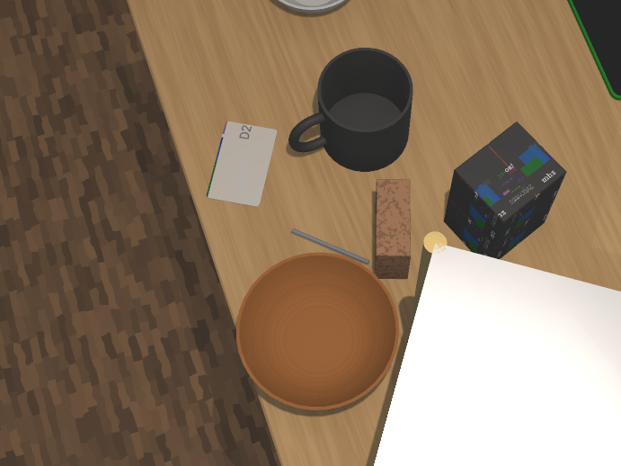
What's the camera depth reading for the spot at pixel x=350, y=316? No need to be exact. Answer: approximately 40 in
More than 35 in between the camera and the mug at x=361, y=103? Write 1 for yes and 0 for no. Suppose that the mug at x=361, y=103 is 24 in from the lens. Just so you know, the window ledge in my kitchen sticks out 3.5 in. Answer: 0
